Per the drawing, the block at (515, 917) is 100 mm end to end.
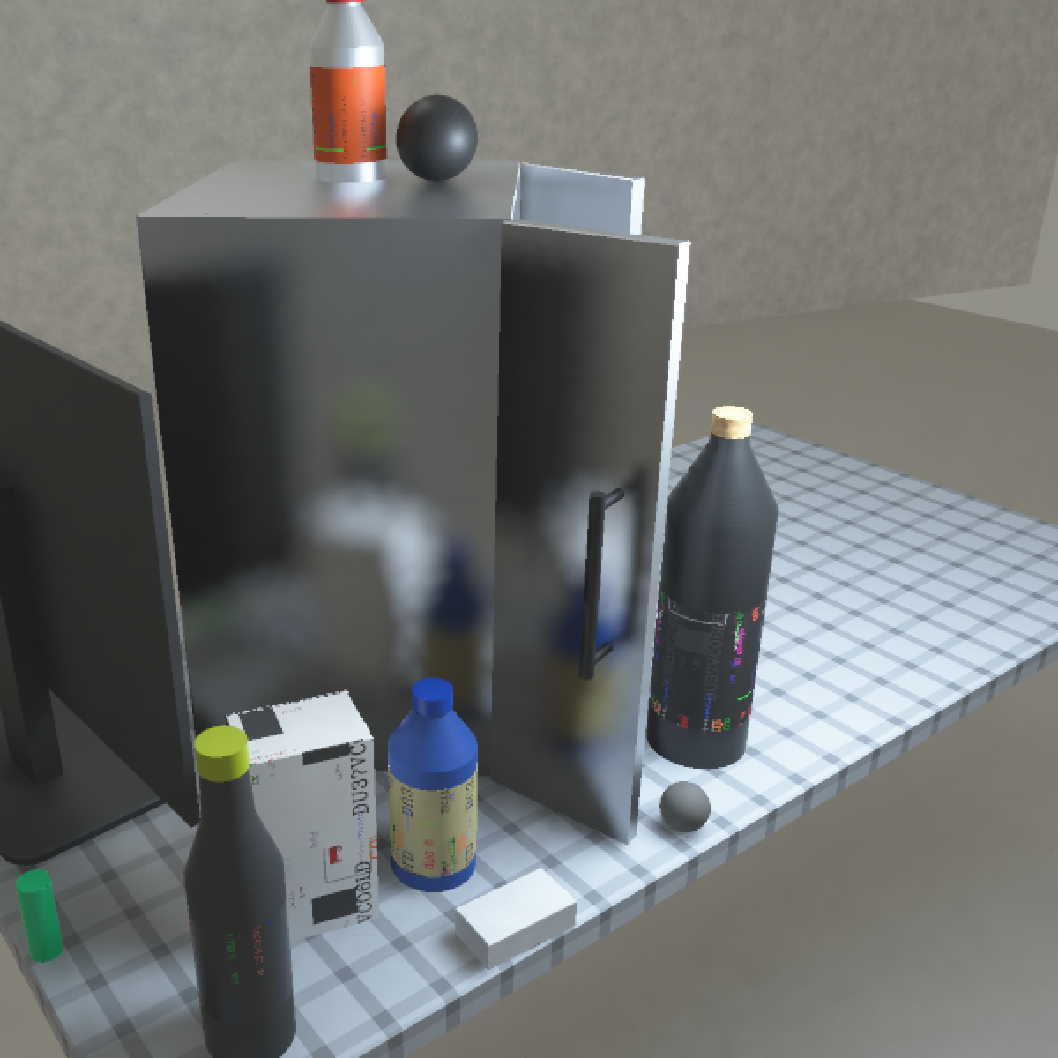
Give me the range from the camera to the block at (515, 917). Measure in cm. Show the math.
Actual span ≈ 10.0 cm (given)
Endpoints: (464, 943), (565, 892)
Apparent span = √((565 - 464)² + (943 - 892)²) = 113 px
Focal length ≈ 1150 px
Depth = focal length · actual span / apparent span = 1150 · 10.0 / 113 = 101.8 cm
